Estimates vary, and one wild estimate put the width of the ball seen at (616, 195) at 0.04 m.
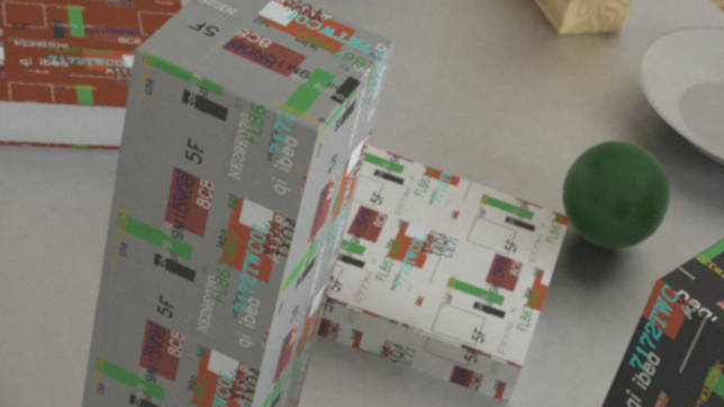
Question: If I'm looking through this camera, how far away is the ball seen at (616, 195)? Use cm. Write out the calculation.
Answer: True span ~ 5.5 cm
Edges: (562, 194), (669, 194)
Span in pixels = 669 - 562 = 107 px
Focal length ~ 1660 px
Distance = focal length * true span / span in pixels = 1660 * 5.5 / 107 = 85.3 cm
